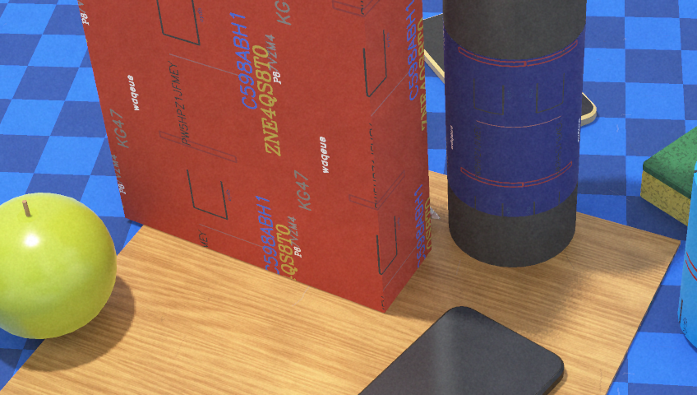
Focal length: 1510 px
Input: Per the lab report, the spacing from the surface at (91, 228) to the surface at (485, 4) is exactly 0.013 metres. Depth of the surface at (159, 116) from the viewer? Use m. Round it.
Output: Approx. 0.85 metres.
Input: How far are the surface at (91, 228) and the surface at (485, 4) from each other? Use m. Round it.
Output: About 0.25 metres, going by the photo. Is 0.013 metres a typo?
